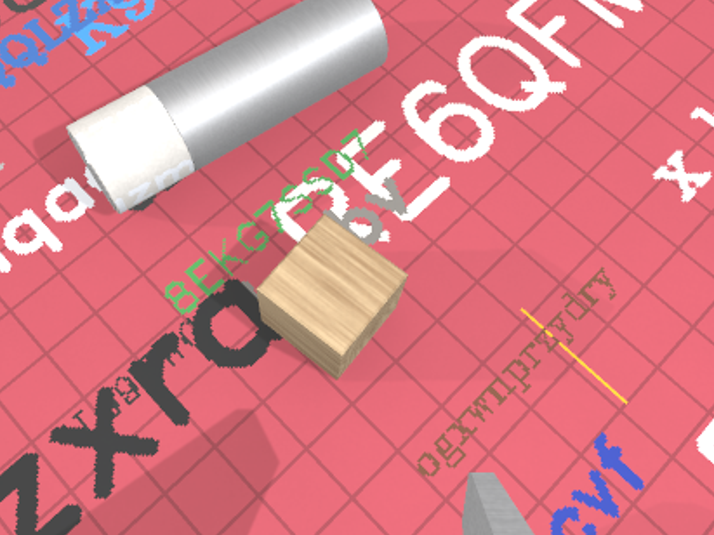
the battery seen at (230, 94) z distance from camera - 14.9 centimeters
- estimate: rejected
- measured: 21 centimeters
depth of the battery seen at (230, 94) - 21 centimeters
